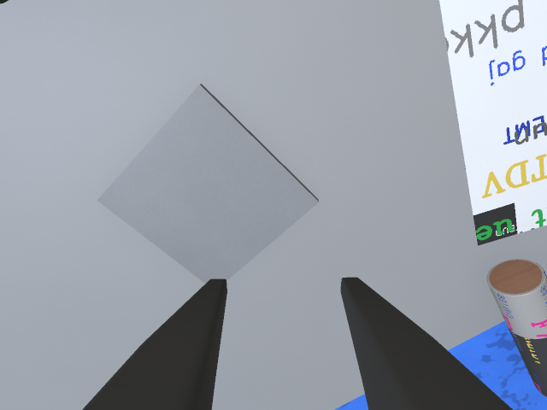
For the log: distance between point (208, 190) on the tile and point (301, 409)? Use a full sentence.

Point (208, 190) on the tile and point (301, 409) are 122 mm apart.

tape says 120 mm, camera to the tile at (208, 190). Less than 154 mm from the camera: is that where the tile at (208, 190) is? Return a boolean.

True

